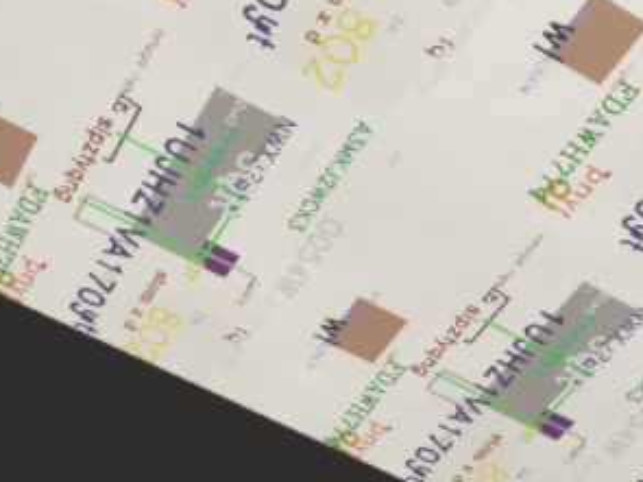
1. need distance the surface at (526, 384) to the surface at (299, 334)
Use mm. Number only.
54
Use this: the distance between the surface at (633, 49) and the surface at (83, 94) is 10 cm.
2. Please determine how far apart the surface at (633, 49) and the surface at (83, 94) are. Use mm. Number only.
100
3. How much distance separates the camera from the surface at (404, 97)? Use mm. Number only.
217
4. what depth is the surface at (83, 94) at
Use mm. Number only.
226
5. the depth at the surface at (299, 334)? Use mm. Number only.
256
